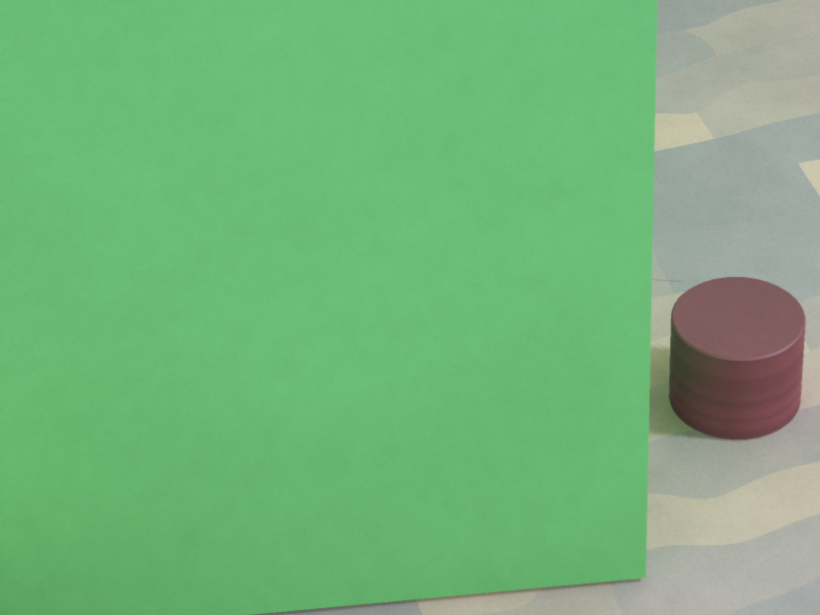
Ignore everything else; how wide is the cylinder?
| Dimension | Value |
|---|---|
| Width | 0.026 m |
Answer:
0.026 m
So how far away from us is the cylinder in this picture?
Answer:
0.546 m
